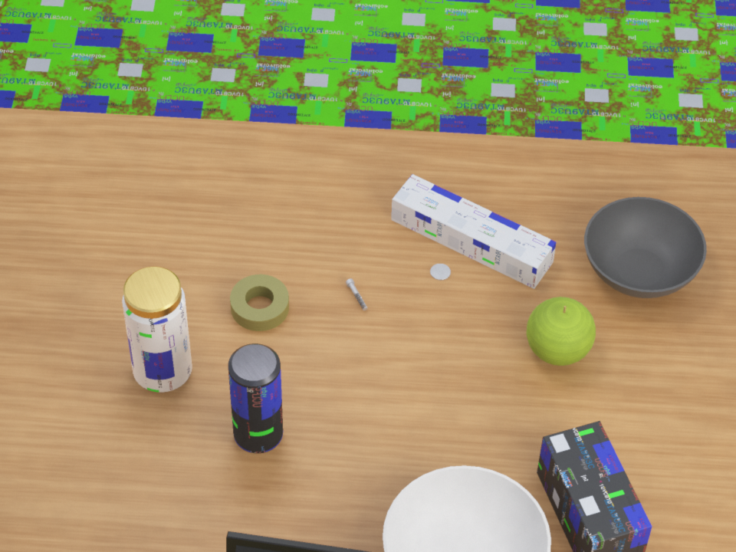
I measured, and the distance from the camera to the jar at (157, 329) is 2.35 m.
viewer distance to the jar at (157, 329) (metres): 2.35
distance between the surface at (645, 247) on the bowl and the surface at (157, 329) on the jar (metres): 0.73
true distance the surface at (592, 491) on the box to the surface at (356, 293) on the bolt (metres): 0.48
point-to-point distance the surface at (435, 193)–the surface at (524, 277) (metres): 0.18
